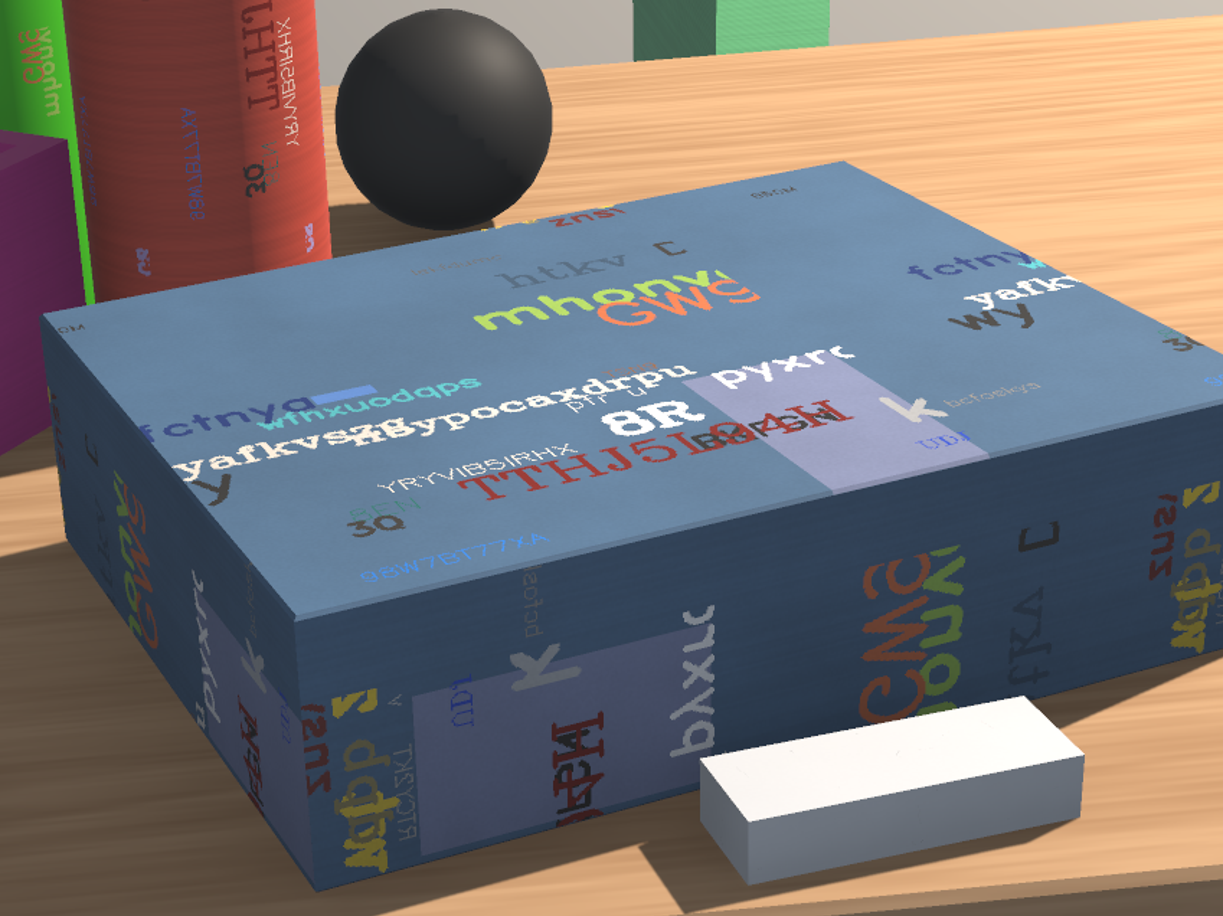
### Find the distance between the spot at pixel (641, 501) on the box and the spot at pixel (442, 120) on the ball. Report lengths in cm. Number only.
31.1

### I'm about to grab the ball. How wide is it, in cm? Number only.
6.7

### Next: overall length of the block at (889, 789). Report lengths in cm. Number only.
7.4

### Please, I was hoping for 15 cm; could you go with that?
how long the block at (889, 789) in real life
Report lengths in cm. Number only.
7.4

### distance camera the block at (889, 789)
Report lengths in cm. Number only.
49.9

